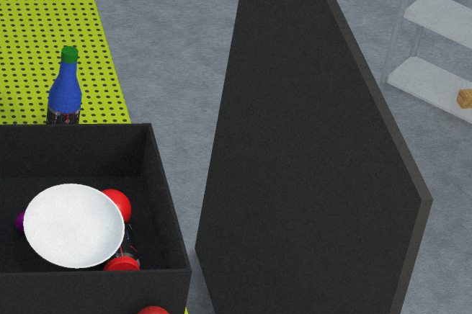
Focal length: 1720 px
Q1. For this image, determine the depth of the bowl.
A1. Around 2.94 metres

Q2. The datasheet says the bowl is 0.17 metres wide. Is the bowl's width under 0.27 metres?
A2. Yes

